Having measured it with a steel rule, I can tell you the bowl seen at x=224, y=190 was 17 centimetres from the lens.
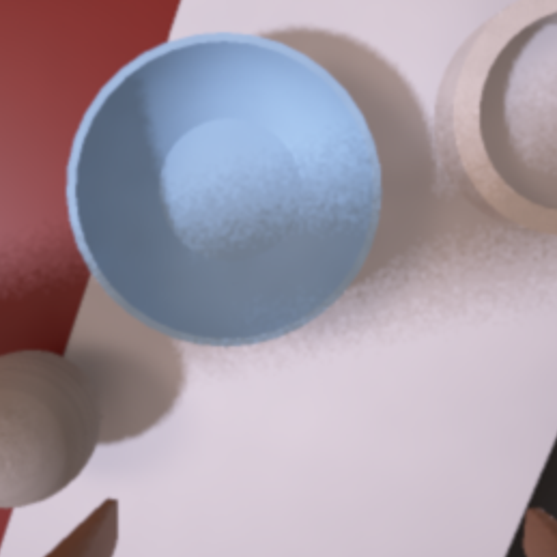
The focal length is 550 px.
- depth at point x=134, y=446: 18.9 centimetres
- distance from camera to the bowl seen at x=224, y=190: 17 centimetres
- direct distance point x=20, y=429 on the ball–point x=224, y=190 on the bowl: 8.6 centimetres
